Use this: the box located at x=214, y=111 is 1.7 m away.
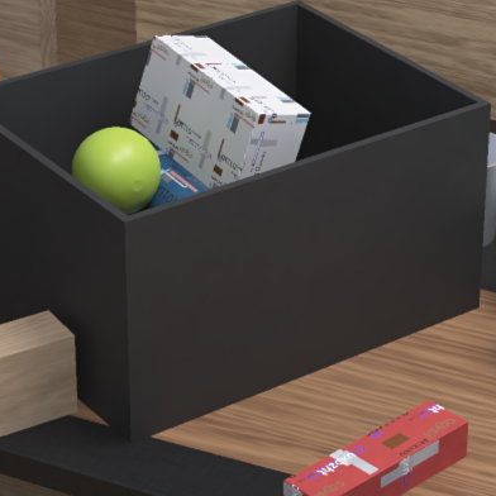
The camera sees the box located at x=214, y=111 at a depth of 1.7 m.
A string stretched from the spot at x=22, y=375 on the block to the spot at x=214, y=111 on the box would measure 0.25 m.
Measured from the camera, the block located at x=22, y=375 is 1.62 m away.
